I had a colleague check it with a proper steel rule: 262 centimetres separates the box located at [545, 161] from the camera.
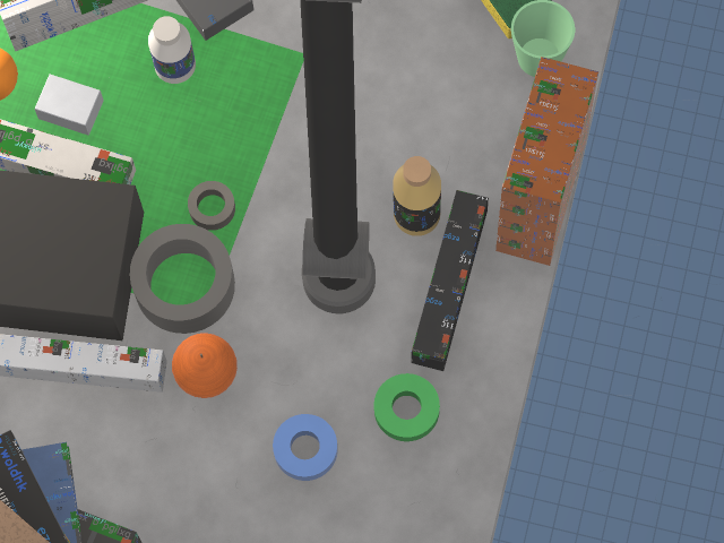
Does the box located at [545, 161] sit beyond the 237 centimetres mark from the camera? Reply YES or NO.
YES
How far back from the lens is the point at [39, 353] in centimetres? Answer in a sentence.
The distance from the camera to the point at [39, 353] is 274 centimetres.
